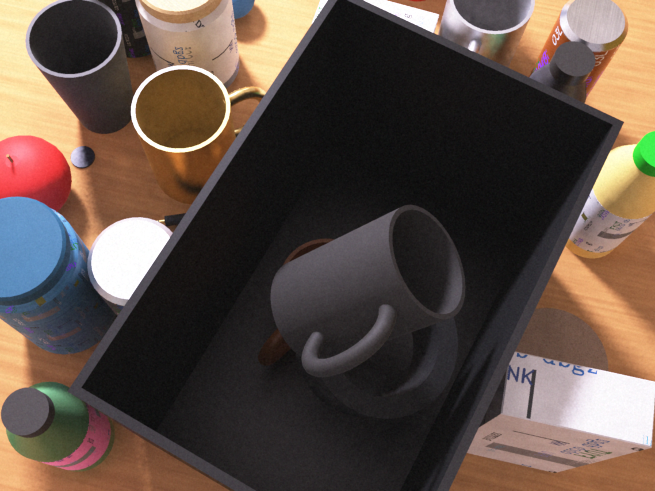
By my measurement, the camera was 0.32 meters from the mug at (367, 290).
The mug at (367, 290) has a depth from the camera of 0.32 meters.
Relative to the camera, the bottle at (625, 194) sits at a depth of 0.43 meters.
